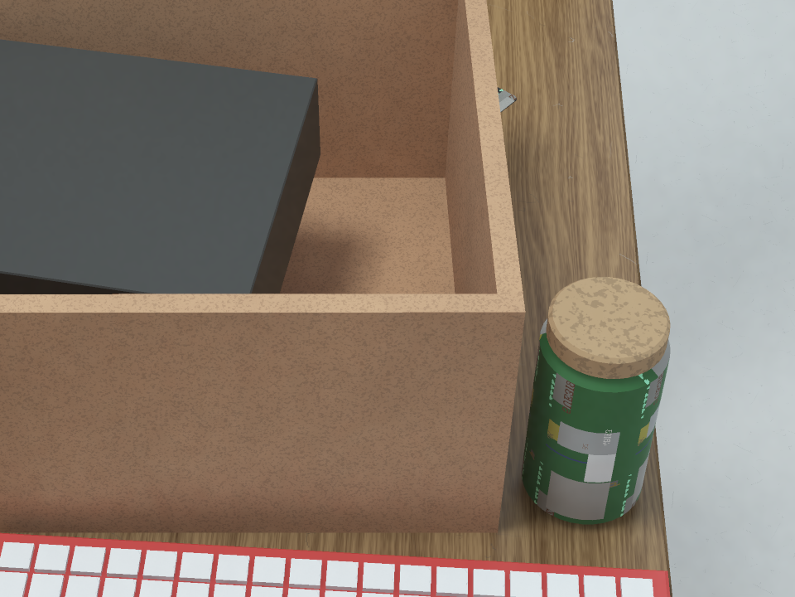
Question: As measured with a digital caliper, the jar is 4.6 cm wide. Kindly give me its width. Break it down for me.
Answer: True span ≈ 4.6 cm, as given
No estimate is needed, so the answer is 4.6 cm.
